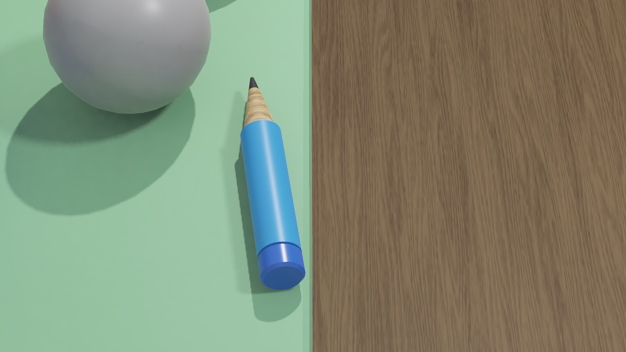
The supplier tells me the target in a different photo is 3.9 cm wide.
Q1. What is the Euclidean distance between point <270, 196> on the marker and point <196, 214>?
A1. Straight line: 2.9 cm.

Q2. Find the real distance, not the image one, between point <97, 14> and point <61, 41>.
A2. Roughly 1.7 cm in a straight line.

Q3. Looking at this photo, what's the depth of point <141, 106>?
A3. 40.3 cm or so.

